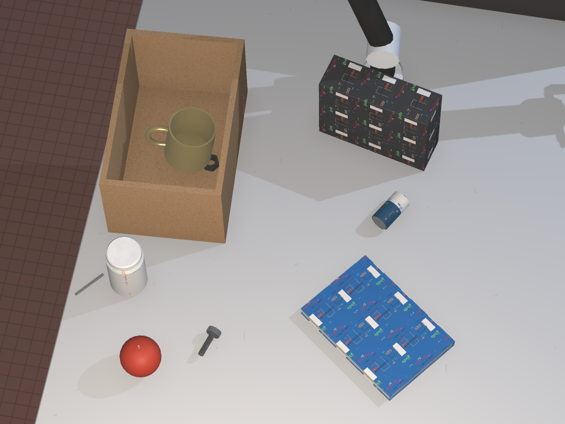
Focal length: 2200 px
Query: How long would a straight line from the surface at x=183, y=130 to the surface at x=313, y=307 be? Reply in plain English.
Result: Straight-line distance, the surface at x=183, y=130 to the surface at x=313, y=307: 0.4 m.
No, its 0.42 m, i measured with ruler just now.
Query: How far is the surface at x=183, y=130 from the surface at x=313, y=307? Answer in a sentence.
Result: In the real scene, the surface at x=183, y=130 and the surface at x=313, y=307 are separated by 0.42 m, point to point.
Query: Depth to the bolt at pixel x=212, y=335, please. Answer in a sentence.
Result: Along the camera's viewing axis, the bolt at pixel x=212, y=335 is 3.82 m out.
